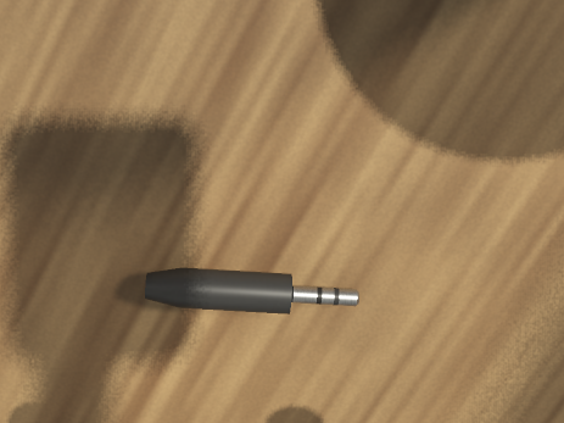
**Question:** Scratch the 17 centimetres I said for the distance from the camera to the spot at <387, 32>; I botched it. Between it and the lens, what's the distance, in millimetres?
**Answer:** 182mm

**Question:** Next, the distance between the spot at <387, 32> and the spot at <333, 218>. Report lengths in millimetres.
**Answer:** 39mm

